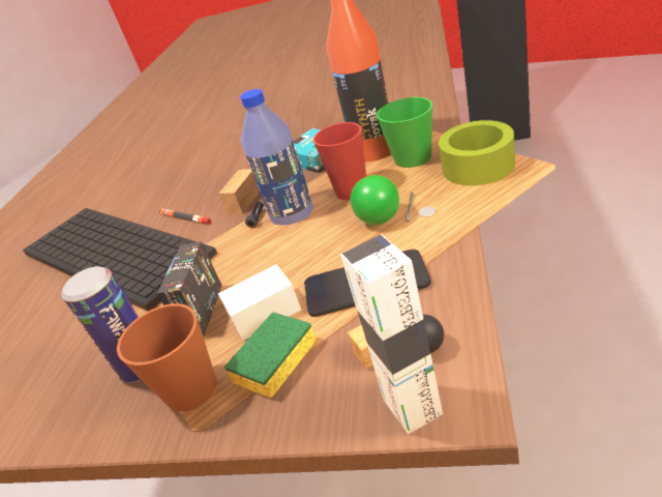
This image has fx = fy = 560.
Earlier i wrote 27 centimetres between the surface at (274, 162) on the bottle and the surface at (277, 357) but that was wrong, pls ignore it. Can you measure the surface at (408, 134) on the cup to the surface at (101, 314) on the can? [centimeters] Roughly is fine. 49 centimetres
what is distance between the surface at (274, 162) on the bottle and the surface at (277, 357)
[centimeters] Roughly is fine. 30 centimetres
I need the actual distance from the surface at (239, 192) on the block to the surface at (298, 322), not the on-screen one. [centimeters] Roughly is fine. 33 centimetres
